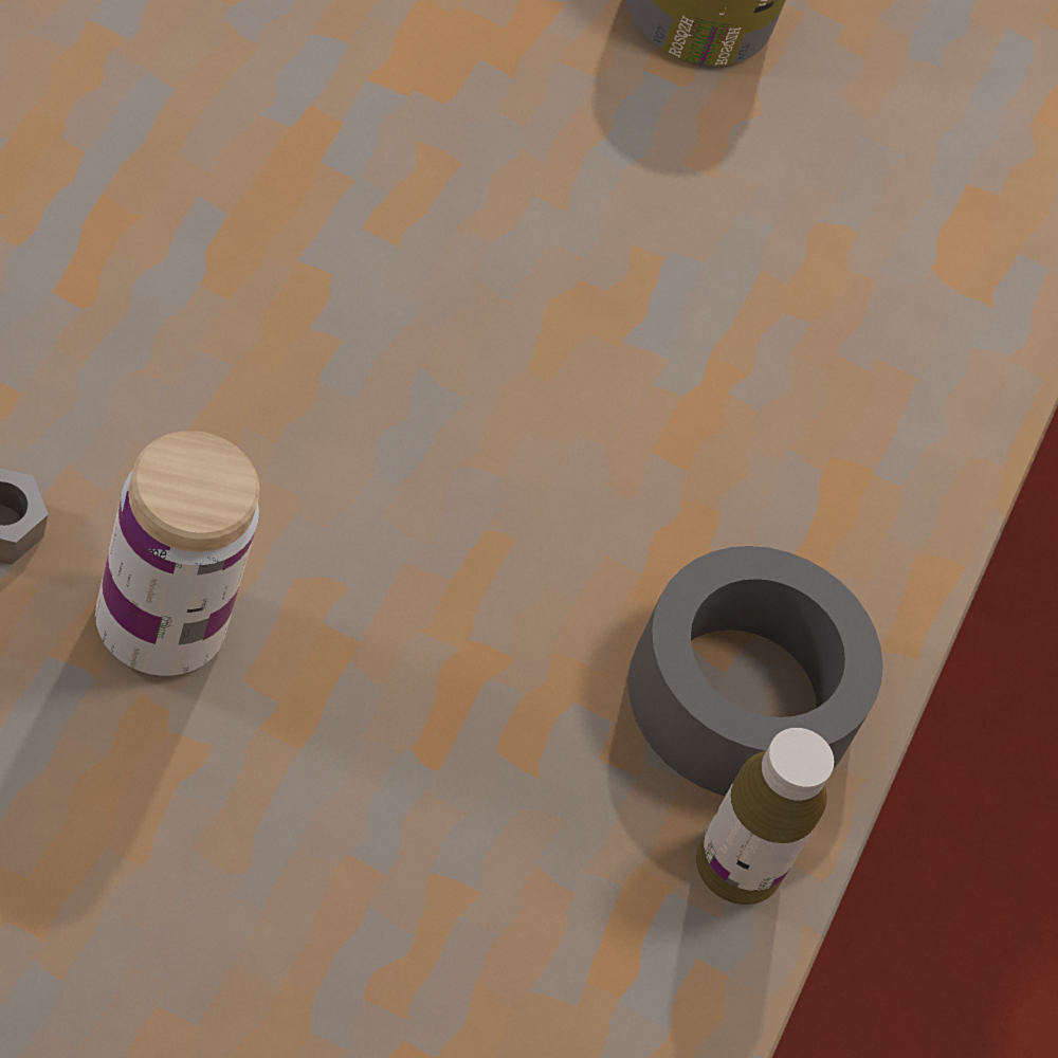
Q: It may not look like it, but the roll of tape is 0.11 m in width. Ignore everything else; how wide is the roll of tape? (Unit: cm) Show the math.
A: Real size ≈ 11.0 cm (as stated)
No estimate is needed, so the answer is 11.0 cm.
